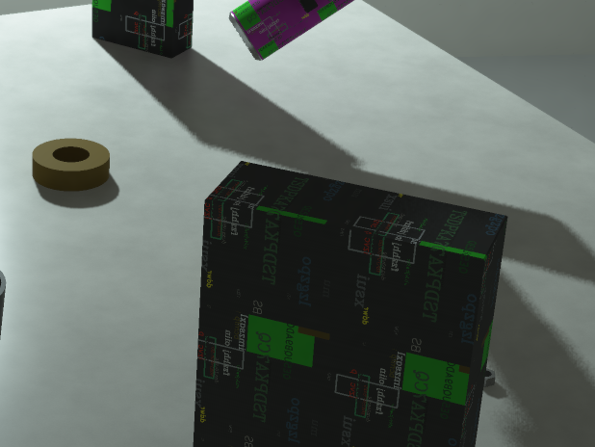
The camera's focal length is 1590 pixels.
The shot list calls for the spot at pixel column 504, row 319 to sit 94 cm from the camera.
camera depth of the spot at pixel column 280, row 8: 142.7 cm.
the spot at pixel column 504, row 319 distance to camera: 119.6 cm.
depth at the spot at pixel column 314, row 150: 144.1 cm.
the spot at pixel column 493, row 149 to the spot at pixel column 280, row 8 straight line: 23.5 cm.
